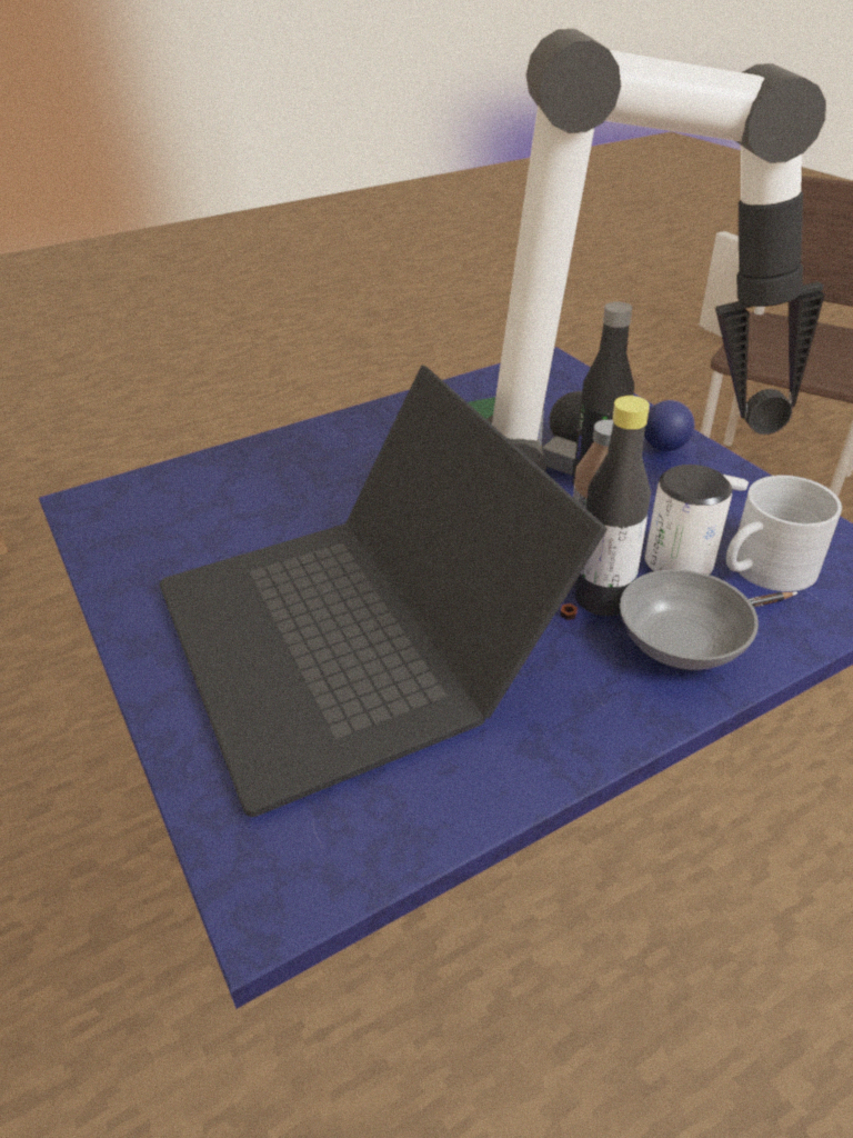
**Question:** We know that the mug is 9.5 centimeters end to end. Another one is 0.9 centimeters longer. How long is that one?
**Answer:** 10.4 centimeters

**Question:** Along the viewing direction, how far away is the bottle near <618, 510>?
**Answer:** Approx. 58.9 centimeters

